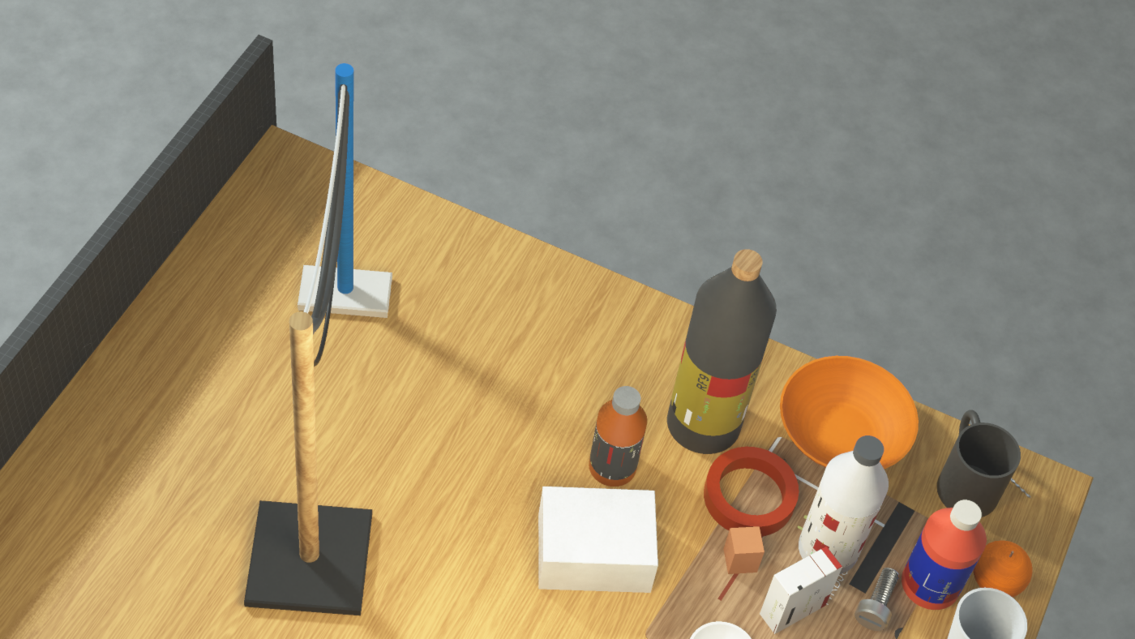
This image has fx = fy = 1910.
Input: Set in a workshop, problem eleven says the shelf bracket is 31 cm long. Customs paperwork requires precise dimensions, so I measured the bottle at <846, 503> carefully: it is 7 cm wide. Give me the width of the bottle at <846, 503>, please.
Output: 7 cm
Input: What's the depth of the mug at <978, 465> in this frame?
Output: about 232 cm
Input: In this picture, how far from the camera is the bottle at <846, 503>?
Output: about 210 cm
